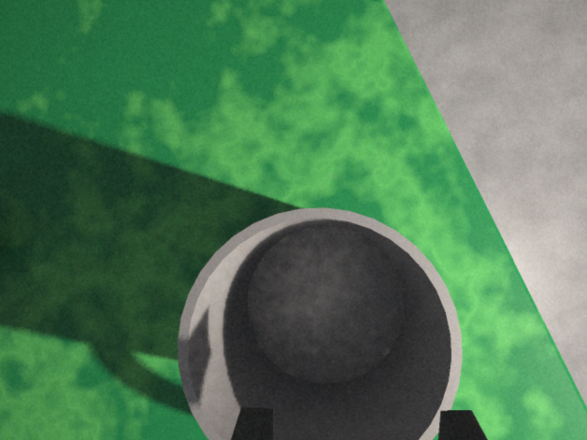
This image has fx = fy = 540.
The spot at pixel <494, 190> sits 87 centimeters from the camera.
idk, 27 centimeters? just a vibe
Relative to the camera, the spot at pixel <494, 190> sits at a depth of 87 centimeters.
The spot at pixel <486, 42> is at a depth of 88 centimeters.
